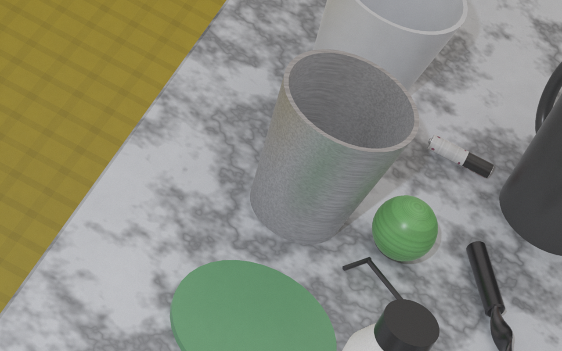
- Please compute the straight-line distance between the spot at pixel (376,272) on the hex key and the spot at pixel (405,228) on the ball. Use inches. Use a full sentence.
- Measured in 3D, the distance from the spot at pixel (376,272) on the hex key to the spot at pixel (405,228) on the ball is 1.3 inches.
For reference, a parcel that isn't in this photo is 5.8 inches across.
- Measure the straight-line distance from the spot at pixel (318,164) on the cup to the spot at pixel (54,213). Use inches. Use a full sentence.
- A string stretched from the spot at pixel (318,164) on the cup to the spot at pixel (54,213) would measure 47.8 inches.
